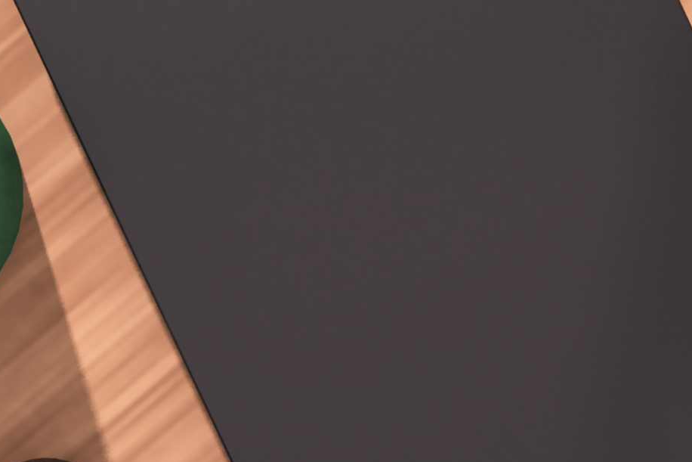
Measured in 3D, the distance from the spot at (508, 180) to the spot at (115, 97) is 11.1 cm.
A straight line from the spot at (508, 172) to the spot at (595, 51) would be 4.1 cm long.
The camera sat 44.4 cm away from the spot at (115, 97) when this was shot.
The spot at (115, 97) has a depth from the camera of 44.4 cm.
